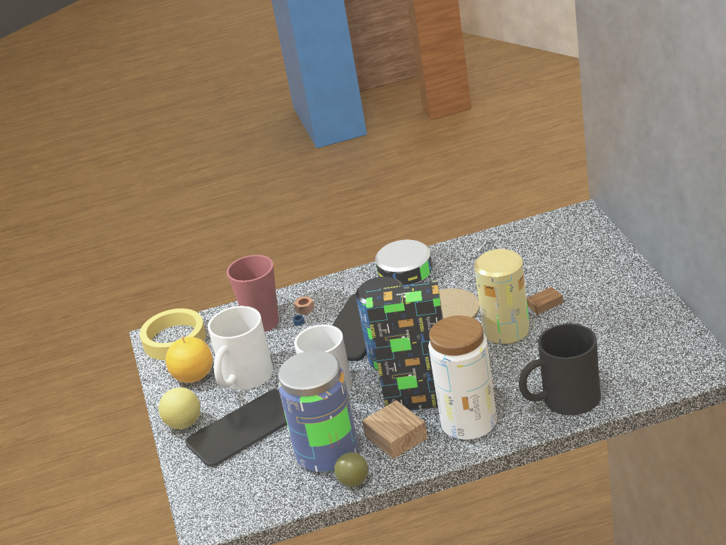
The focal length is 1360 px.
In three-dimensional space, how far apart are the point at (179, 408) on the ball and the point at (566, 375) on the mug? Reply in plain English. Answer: 52 cm or so.
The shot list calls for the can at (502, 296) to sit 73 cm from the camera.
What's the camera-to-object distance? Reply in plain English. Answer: Estimated at 185 cm.
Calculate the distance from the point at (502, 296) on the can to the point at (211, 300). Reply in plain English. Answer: Approximately 185 cm.
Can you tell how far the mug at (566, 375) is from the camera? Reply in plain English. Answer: Estimated at 172 cm.
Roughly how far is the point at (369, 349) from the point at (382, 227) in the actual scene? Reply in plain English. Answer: Roughly 191 cm in a straight line.
